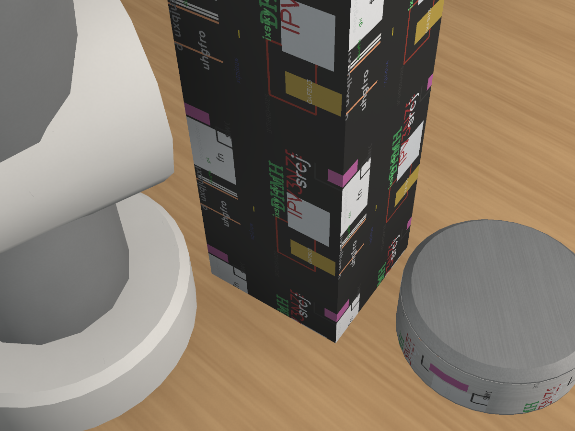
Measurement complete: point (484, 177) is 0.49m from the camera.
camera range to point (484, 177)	0.49m
